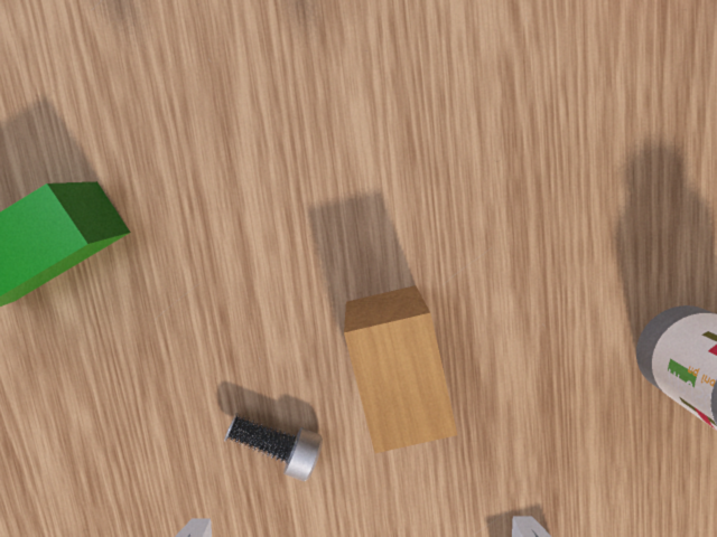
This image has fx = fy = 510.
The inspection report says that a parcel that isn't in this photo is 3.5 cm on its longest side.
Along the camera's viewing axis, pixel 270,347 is 27.2 cm out.
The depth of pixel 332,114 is 25 cm.
